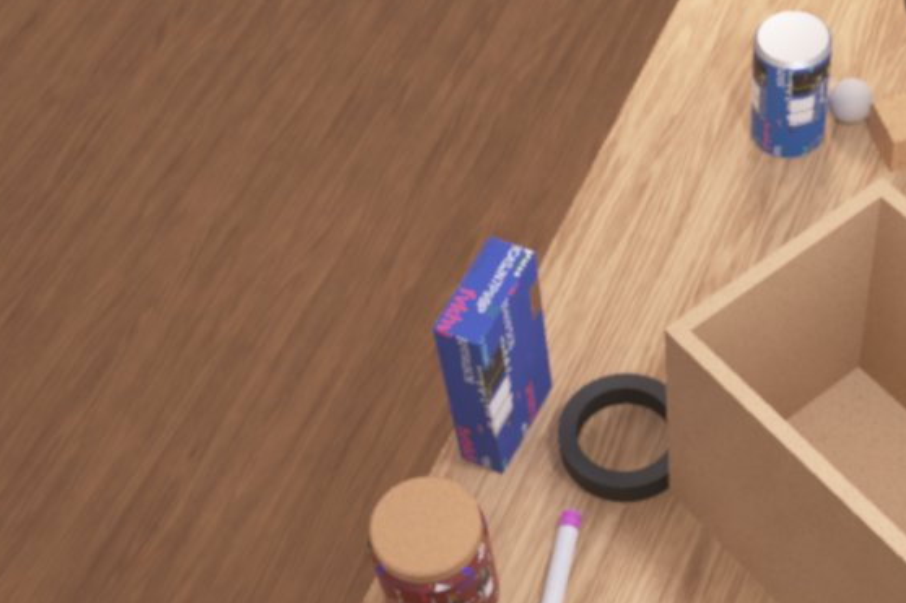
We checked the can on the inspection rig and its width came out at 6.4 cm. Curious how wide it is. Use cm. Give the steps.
True size = 6.4 cm (as stated)
No estimate is needed, so the answer is 6.4 cm.
